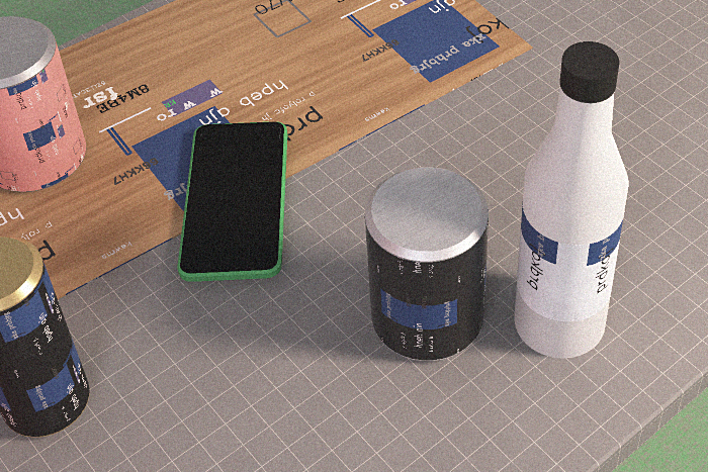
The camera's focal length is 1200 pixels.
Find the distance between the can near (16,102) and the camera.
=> 0.807 m.
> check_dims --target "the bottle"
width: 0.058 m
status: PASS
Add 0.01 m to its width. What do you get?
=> 0.068 m.
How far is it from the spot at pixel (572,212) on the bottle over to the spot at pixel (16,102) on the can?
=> 0.388 m.
